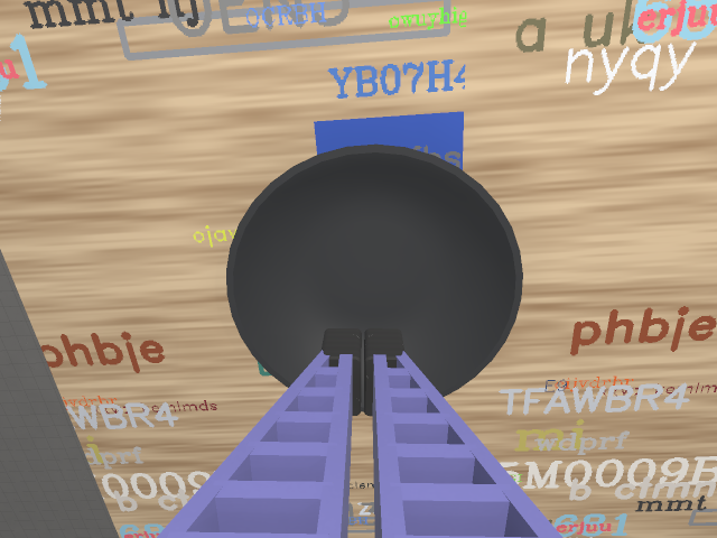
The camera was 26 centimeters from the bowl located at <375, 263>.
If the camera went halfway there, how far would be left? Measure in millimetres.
130
